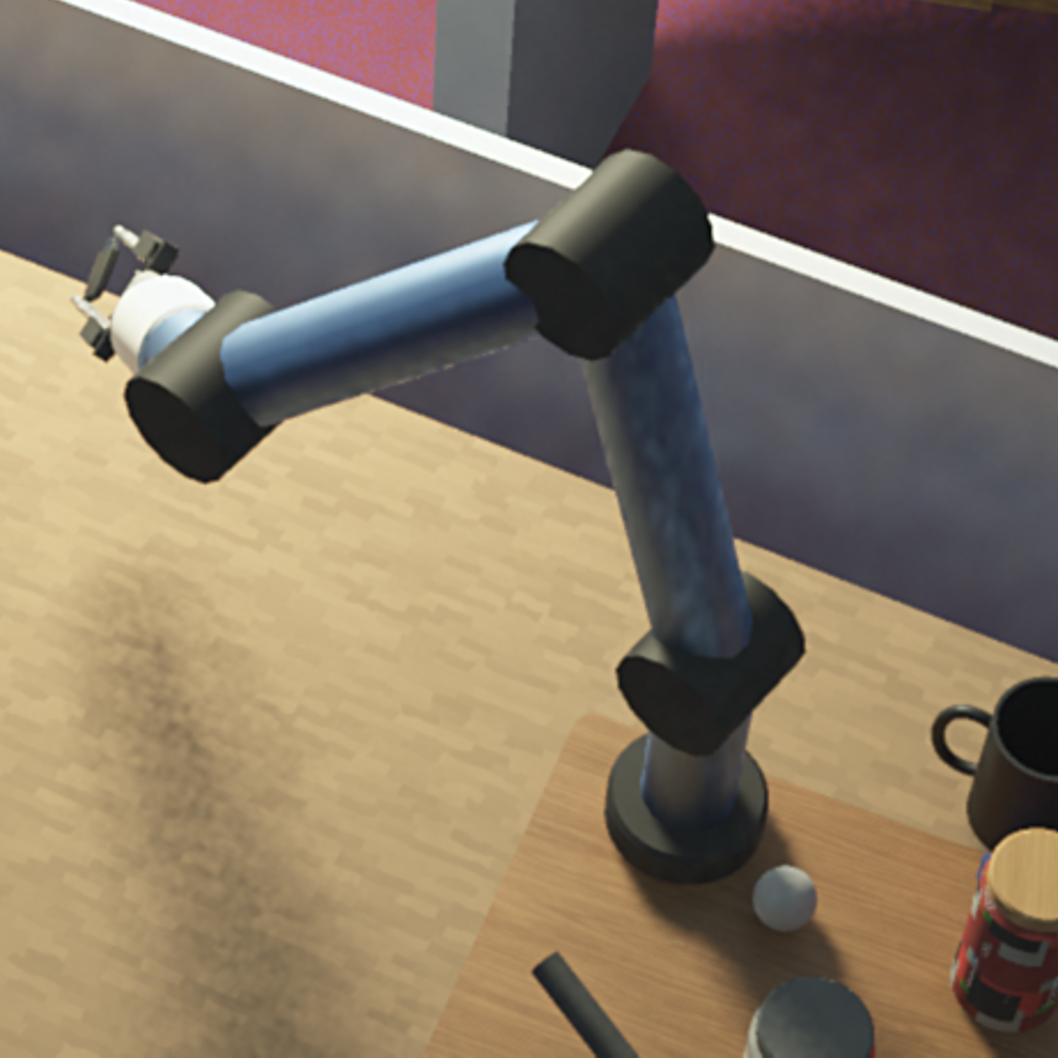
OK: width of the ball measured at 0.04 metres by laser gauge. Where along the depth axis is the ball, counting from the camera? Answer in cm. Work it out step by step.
Real size: about 4.0 cm (given)
Endpoints: (753, 899), (815, 899)
Size in pixels = 815 - 753 = 62 px
Focal length: about 3440 px
Depth = focal length * real size / size in pixels = 3440 * 4.0 / 62 = 221.9 cm
